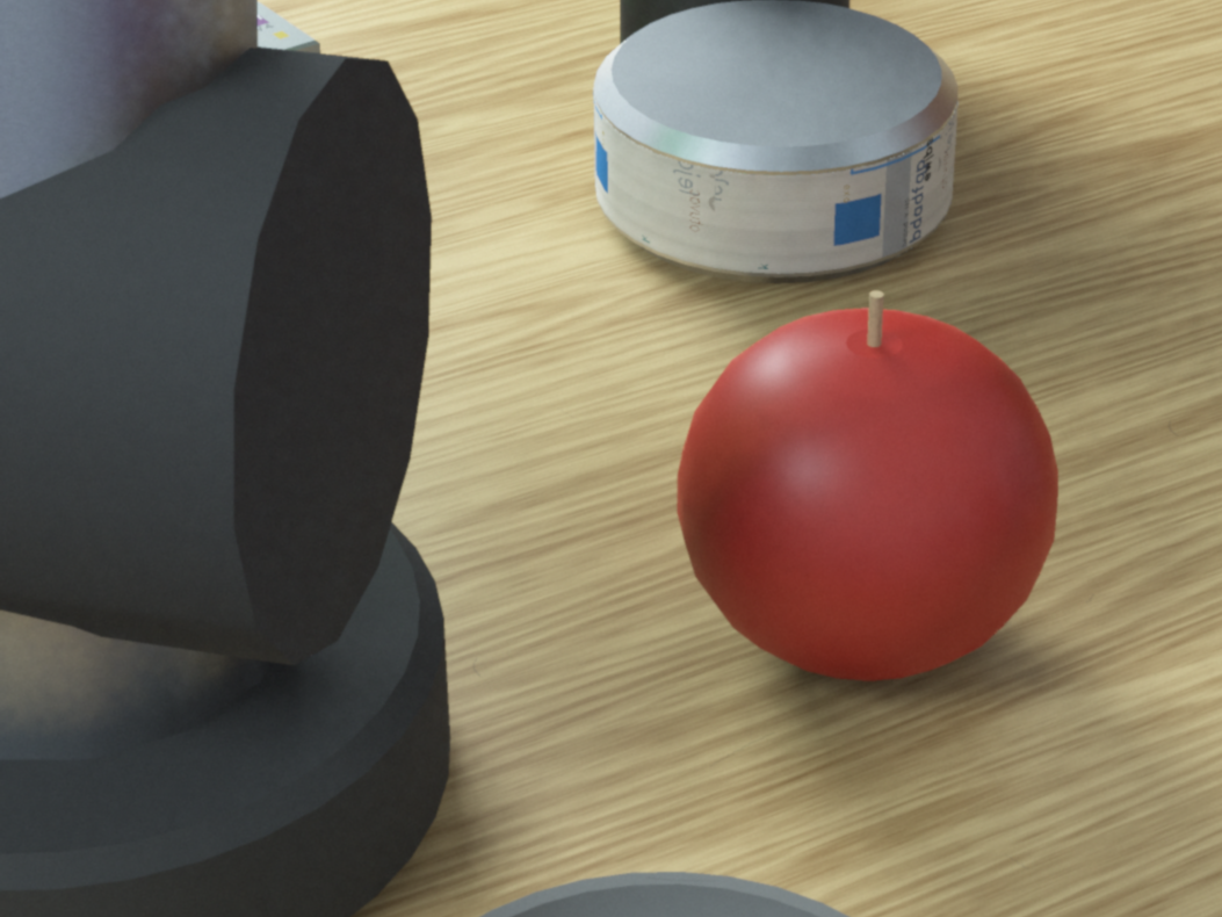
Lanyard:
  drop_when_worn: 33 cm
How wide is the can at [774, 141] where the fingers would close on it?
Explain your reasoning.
Distance ≈ 66.8 cm
Endpoints: (594, 141), (954, 141)
Span in the image = 954 - 594 = 360 px
Focal length ≈ 2900 px
Actual span = distance · span in the image / focal length = 66.8 · 360 / 2900 = 8.3 cm
